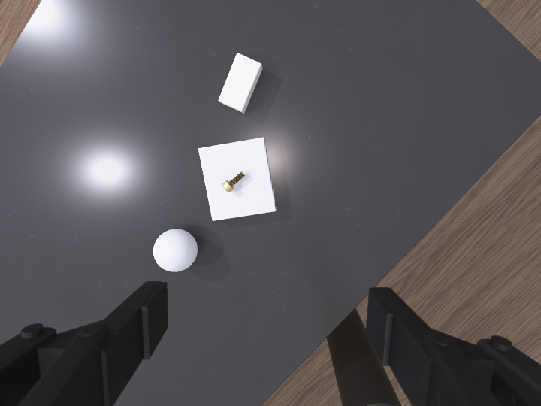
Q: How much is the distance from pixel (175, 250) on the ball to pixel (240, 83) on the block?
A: 22.2 centimeters
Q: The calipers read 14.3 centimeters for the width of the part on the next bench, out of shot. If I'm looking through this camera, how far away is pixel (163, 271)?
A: 46 centimeters
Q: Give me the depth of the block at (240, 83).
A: 38.8 centimeters
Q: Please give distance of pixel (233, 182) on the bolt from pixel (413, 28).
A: 29.4 centimeters
